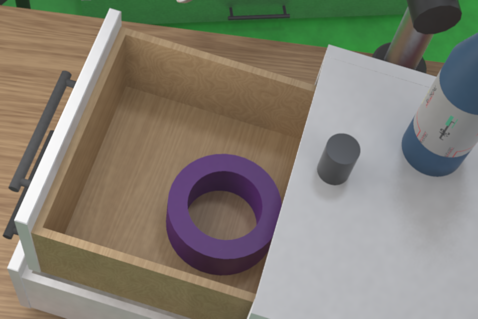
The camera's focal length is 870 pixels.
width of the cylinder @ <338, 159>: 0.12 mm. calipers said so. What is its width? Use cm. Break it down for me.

0.12 mm can't be right, so I'll go by the picture.
Depth ≈ 76.7 cm
Edge pixels: (323, 151), (353, 166)
Apparent size = √((353 - 323)² + (166 - 151)²) = 34 px
True size = depth · apparent size / focal length = 76.7 · 34 / 870 = 3.0 cm
